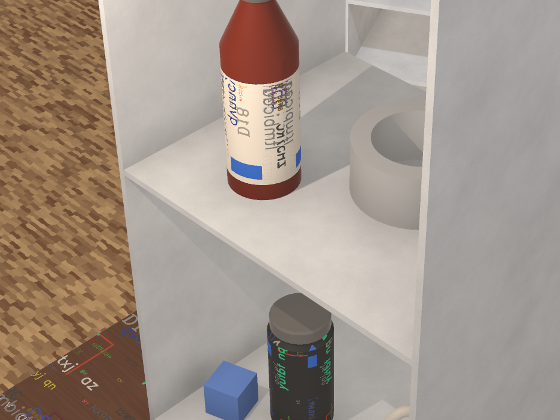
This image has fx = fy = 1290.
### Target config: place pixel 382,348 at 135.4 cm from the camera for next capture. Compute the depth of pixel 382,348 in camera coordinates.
130.1 cm.

